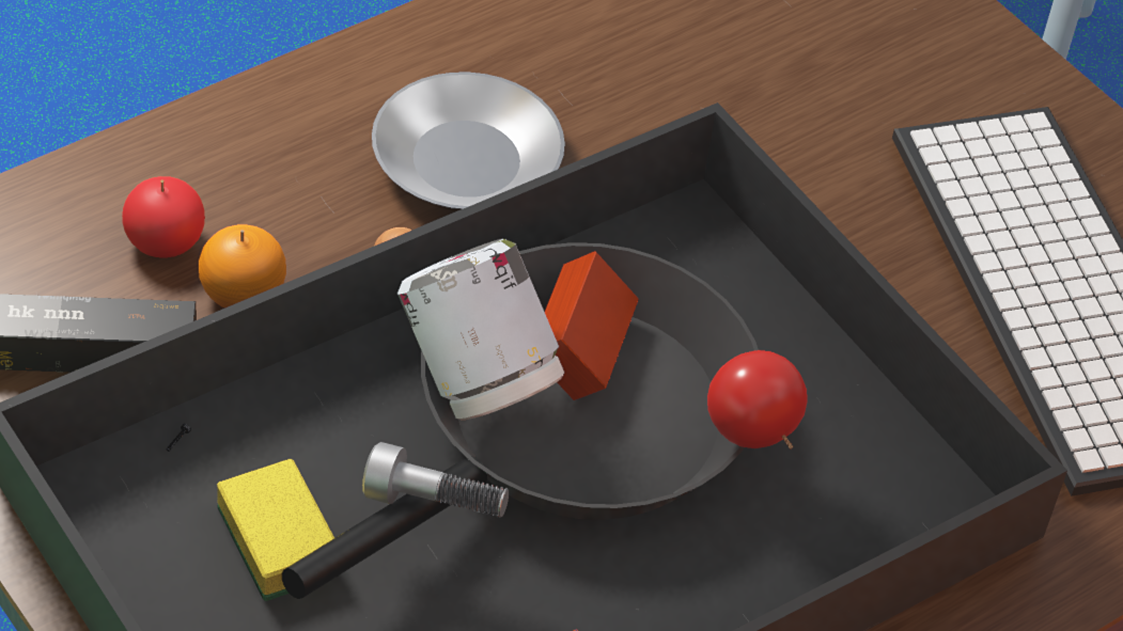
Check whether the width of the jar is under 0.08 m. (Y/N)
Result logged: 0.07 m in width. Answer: Y.
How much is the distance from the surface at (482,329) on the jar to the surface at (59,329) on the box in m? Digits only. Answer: 0.25
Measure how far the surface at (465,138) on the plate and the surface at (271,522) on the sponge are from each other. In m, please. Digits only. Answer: 0.34
